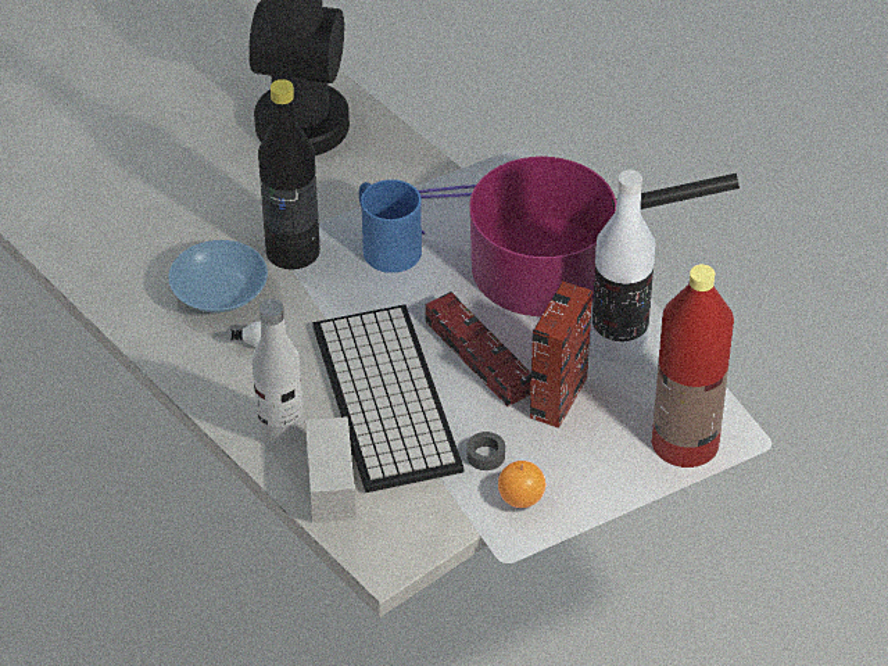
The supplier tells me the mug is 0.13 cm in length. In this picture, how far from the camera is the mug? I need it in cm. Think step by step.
0.13 cm can't be right, so I'll go by the picture.
Actual size ≈ 12.8 cm
Opposite edges: (388, 179), (396, 272)
Size in the image = √((396 − 388)² + (272 − 179)²) = 93 px
Focal length ≈ 2480 px
Distance = focal length × actual size / size in the image = 2480 × 12.8 / 93 = 341.3 cm
